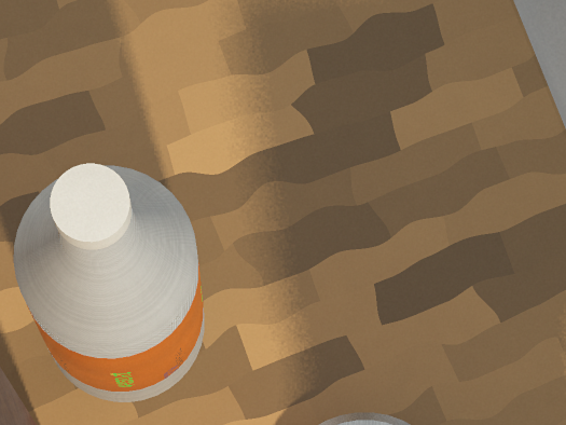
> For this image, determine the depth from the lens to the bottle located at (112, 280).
About 117 centimeters
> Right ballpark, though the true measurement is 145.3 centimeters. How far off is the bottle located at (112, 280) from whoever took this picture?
145.3 centimeters
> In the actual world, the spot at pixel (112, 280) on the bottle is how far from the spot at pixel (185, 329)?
About 14.4 centimeters
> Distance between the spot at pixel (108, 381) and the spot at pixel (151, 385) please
About 4.9 centimeters
